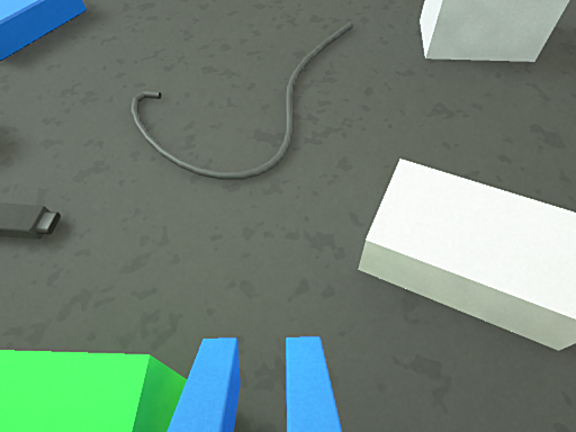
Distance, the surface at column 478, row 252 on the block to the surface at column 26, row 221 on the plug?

20.1 cm

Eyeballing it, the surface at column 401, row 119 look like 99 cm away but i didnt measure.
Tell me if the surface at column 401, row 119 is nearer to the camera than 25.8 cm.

Yes

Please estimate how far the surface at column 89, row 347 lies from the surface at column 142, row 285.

3.1 cm

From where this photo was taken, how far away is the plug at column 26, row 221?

17.7 cm

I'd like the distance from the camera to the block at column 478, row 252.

13.8 cm

